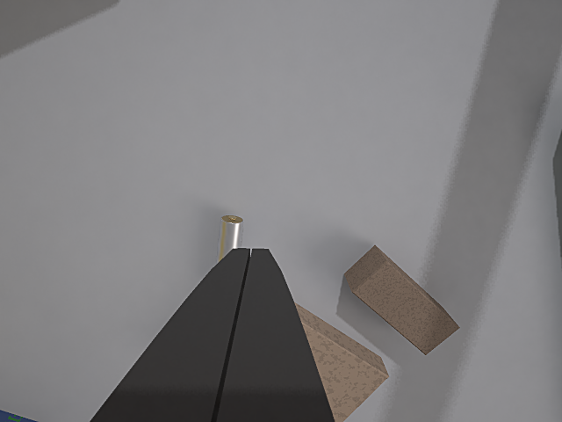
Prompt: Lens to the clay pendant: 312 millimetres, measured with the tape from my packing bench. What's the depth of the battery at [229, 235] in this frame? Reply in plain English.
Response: Its depth is about 200 millimetres.

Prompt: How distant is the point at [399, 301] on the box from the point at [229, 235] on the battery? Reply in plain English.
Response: Around 112 millimetres, point to point.

